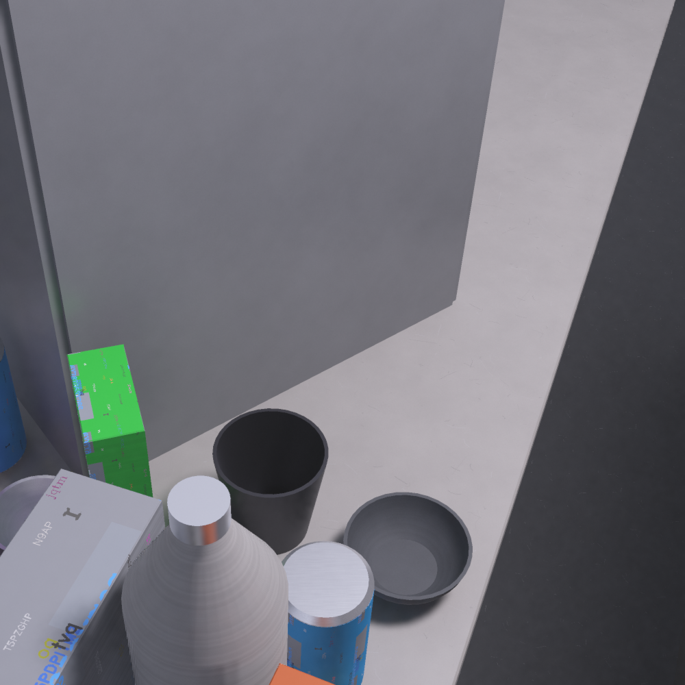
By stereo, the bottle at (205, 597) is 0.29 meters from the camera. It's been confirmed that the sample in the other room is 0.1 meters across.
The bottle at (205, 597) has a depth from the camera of 0.29 meters.
